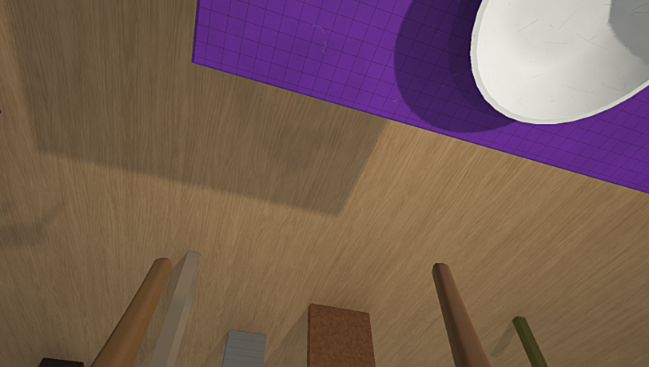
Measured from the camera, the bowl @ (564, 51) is 205 millimetres away.
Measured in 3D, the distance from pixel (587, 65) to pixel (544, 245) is 1794 millimetres.
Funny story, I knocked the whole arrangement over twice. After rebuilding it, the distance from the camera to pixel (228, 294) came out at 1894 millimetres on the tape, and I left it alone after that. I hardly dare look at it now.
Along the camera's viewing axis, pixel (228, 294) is 1894 millimetres out.
